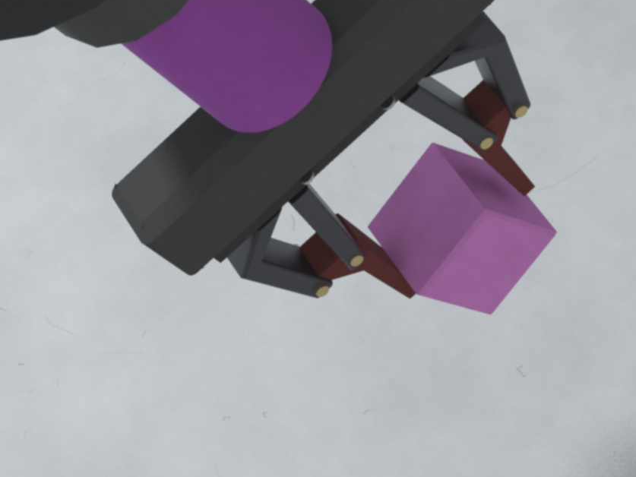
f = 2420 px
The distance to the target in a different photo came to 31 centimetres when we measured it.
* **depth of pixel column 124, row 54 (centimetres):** 106
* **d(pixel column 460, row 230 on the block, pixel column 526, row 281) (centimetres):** 22
